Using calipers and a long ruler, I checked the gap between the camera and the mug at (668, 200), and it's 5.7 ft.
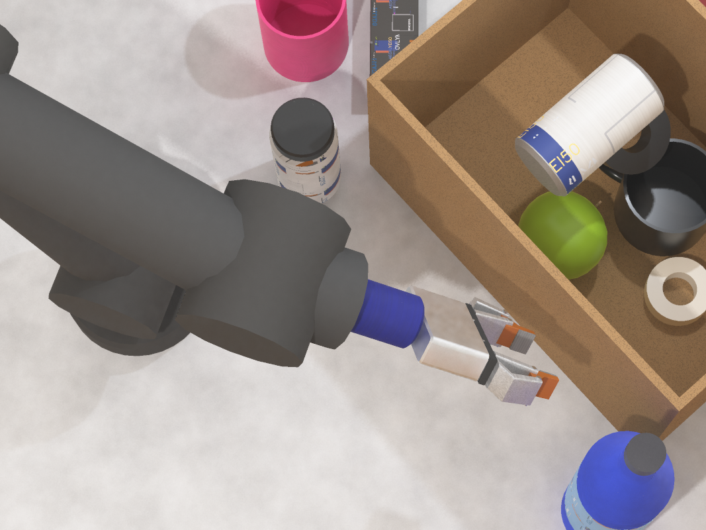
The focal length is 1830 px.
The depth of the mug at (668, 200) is 5.7 ft.
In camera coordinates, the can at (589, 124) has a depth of 5.1 ft.
